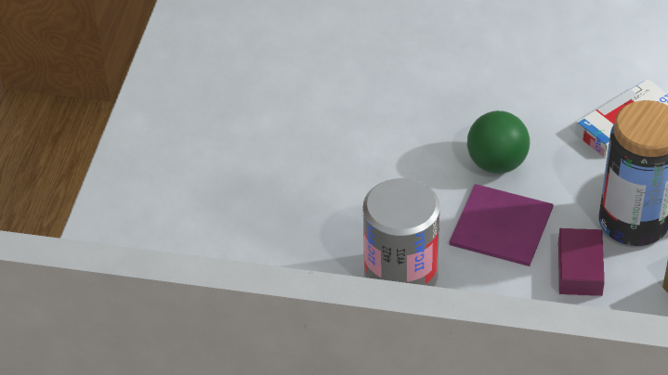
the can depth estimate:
5 ft.
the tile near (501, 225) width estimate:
0.3 ft.
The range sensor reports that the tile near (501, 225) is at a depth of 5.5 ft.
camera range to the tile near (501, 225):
5.5 ft.
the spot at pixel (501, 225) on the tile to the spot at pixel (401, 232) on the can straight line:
0.6 ft.
